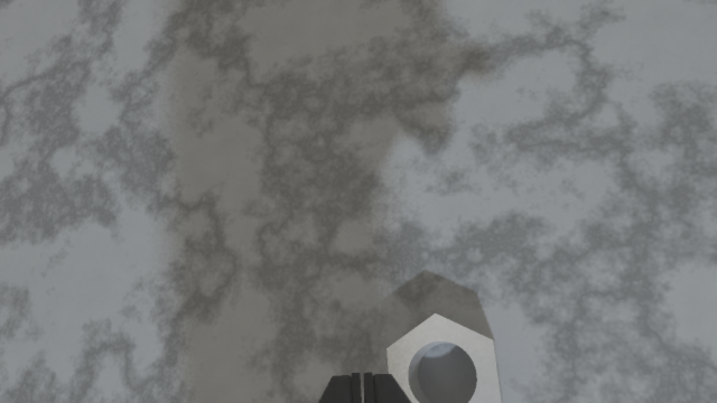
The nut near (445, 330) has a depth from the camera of 20.2 centimeters.
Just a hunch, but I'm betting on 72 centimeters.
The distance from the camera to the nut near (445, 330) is 20.2 centimeters.
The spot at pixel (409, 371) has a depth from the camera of 20.4 centimeters.
